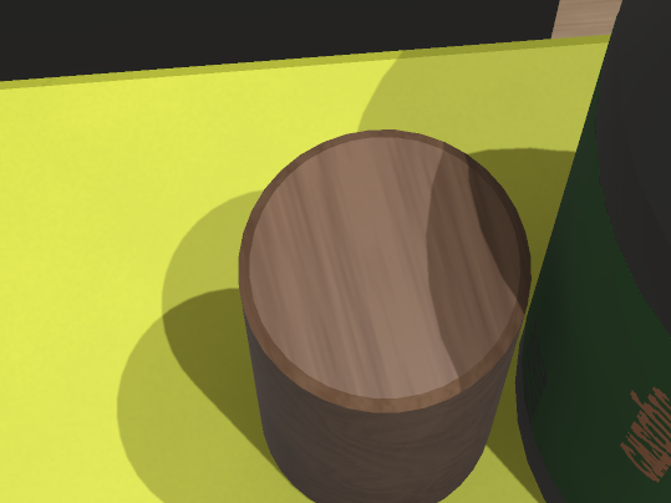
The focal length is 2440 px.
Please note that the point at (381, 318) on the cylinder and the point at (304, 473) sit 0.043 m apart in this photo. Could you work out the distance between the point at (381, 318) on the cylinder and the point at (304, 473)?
0.043 m
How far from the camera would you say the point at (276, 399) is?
0.214 m
